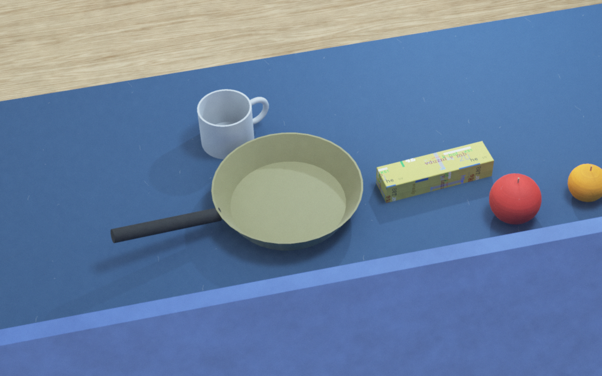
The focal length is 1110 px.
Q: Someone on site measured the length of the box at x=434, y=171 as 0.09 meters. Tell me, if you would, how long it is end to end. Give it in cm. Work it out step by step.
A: Actual span = 9.0 cm (your figure)
So the length is 9.0 cm.
